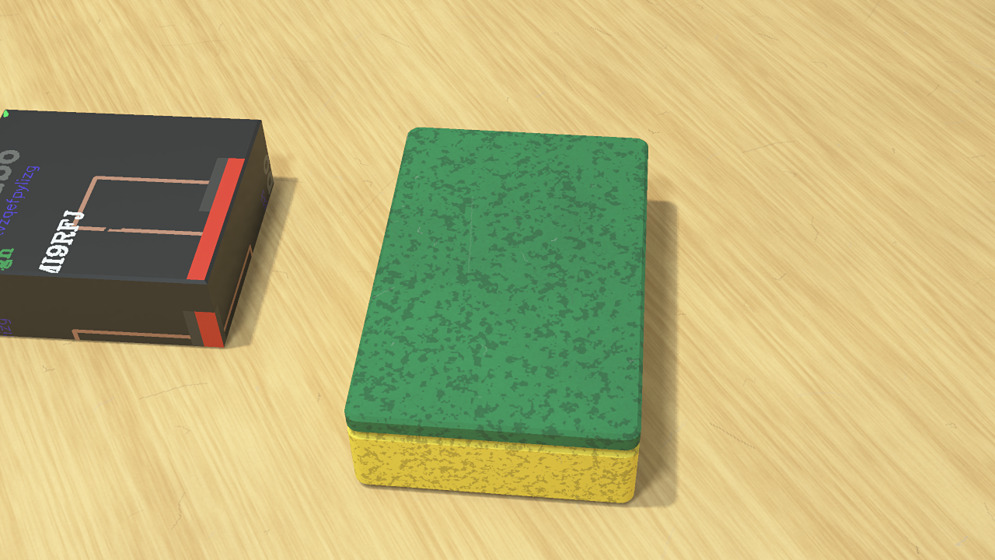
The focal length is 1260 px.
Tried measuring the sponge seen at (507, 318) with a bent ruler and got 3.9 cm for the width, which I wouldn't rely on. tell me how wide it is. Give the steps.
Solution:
Depth ≈ 31.7 cm
Endpoints: (369, 301), (643, 321)
Size in the image = √((643 - 369)² + (321 - 301)²) = 275 px
True size = depth × size in the image / focal length = 31.7 × 275 / 1260 = 6.9 cm
